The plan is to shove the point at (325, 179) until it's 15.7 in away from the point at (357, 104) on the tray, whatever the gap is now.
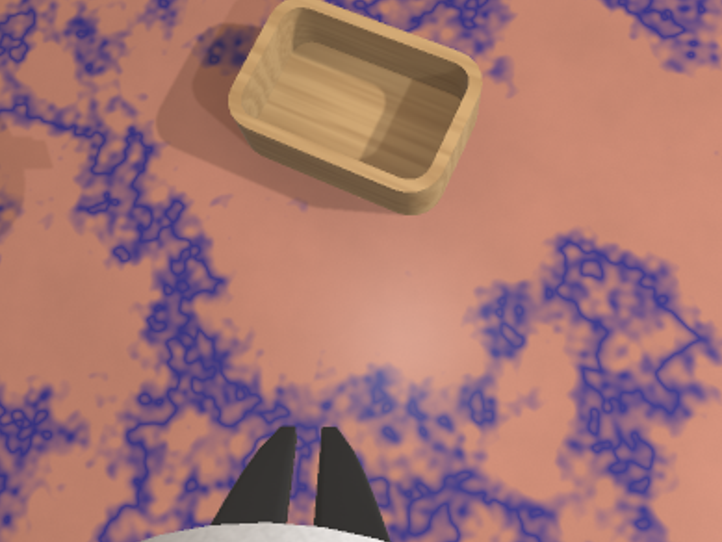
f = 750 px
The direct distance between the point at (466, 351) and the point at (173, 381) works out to 5.7 in.
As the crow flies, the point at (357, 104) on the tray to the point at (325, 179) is 1.8 in.
